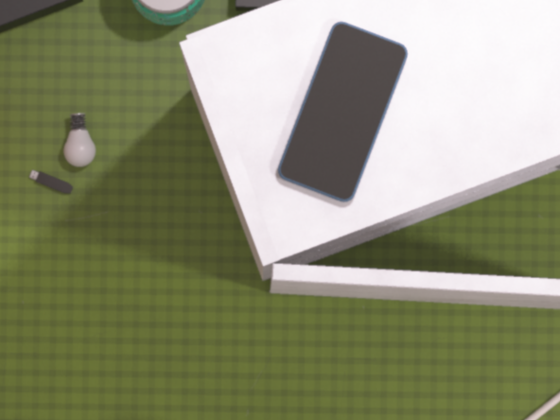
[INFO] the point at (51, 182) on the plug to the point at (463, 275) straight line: 0.67 m
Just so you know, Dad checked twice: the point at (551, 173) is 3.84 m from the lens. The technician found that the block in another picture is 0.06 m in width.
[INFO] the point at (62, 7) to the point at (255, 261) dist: 0.31 m
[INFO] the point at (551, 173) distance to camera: 3.84 m
